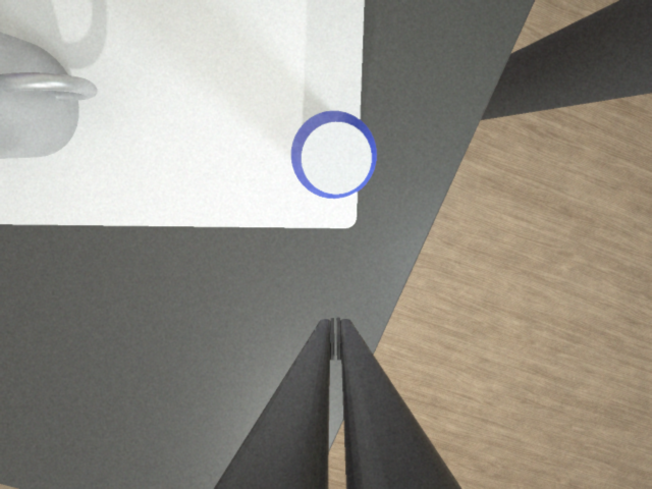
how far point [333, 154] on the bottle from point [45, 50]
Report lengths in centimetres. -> Roughly 26.3 centimetres.
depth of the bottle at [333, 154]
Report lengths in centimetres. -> 15.2 centimetres from the camera.
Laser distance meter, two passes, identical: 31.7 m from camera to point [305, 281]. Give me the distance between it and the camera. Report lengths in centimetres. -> That 31.7 m doesn't fit this picture. I'd estimate 31.7 centimetres.
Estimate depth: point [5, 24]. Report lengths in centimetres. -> Roughly 26 centimetres.
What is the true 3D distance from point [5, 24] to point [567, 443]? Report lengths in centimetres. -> Looks like 171.5 centimetres.
